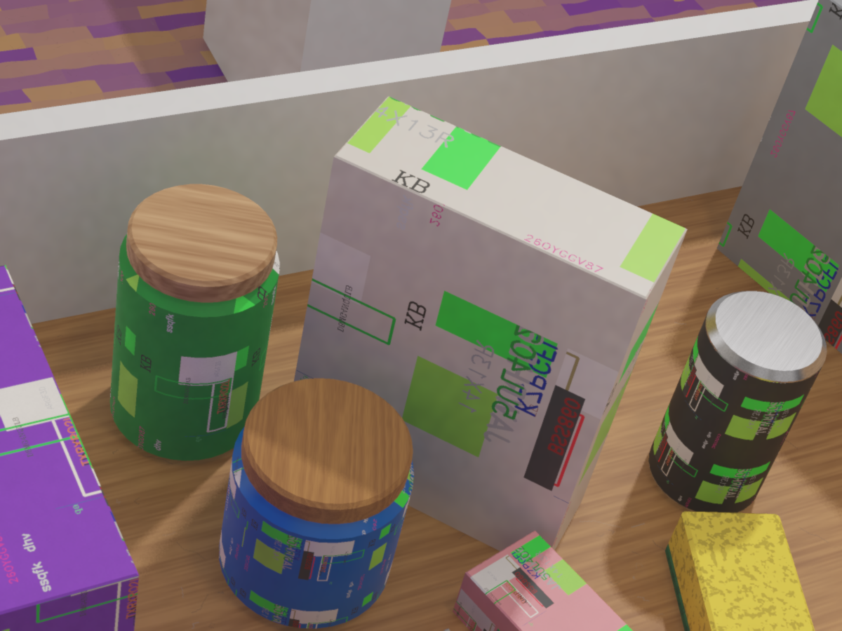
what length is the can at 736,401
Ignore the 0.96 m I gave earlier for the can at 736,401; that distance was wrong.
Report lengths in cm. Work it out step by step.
Distance ≈ 91.8 cm
Opposite edges: (681, 506), (785, 299)
Apparent size = √((785 − 681)² + (506 − 299)²) = 232 px
Focal length ≈ 1670 px
Actual size = distance × apparent size ÷ focal length = 91.8 × 232 ÷ 1670 = 12.8 cm
